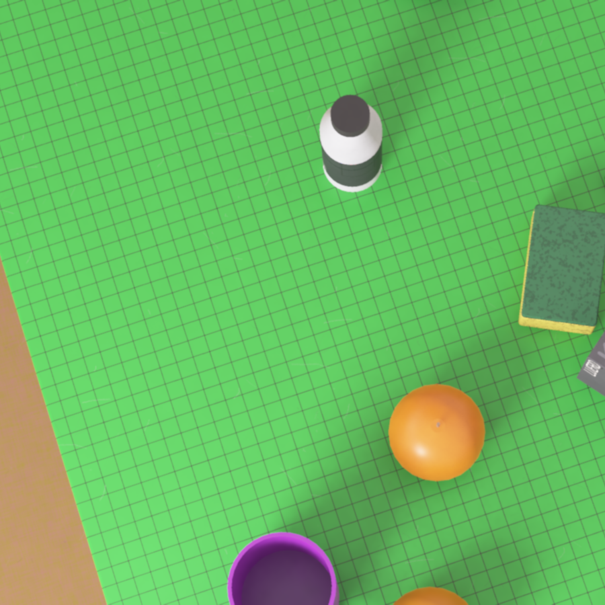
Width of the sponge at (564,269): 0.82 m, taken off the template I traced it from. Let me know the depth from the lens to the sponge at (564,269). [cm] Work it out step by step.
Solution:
0.82 m can't be right, so I'll go by the picture.
True size ≈ 6.1 cm
Edges: (525, 264), (602, 274)
Apparent size = √((602 - 525)² + (274 - 264)²) = 78 px
Focal length ≈ 2050 px
Distance = focal length × true size / apparent size = 2050 × 6.1 / 78 = 160.3 cm
